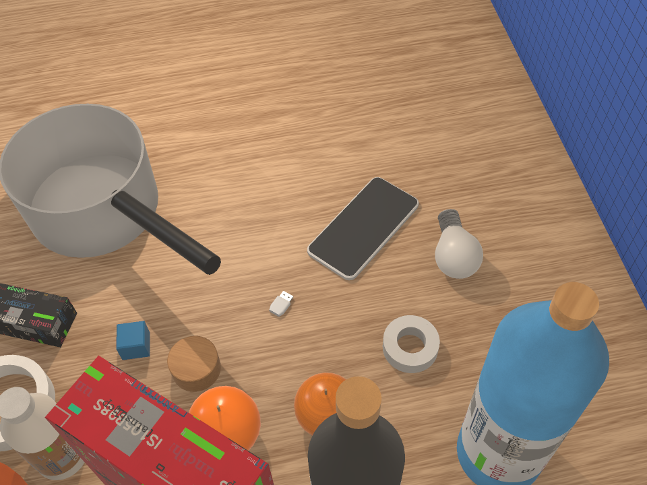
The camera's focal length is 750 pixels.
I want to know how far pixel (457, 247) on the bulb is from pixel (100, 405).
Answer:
43.7 centimeters
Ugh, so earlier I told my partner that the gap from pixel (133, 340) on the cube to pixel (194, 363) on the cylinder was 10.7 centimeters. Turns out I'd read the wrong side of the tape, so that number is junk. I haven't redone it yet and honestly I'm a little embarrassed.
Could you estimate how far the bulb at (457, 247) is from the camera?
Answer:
85.3 centimeters
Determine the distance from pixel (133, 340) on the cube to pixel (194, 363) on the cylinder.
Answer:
7.5 centimeters
